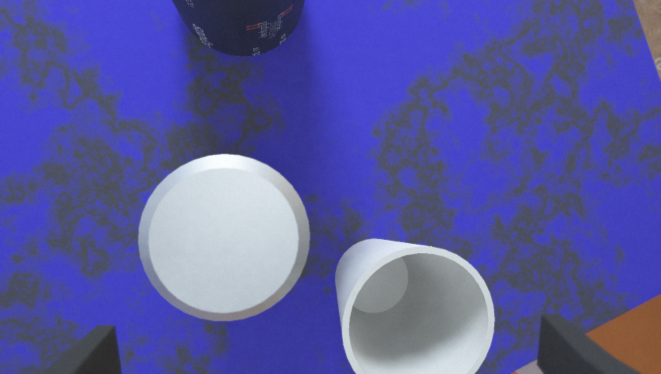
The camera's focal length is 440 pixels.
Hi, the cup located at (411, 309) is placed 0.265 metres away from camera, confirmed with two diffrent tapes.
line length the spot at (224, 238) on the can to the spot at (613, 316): 0.296 metres
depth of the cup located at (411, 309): 0.265 metres
